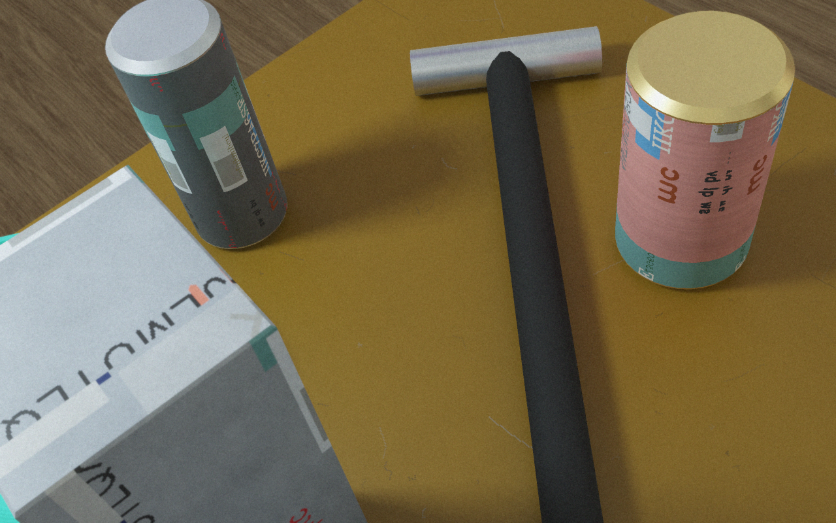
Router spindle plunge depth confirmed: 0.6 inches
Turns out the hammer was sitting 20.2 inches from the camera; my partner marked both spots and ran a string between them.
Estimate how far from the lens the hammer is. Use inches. 20.2 inches
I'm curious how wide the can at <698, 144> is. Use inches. 2.9 inches
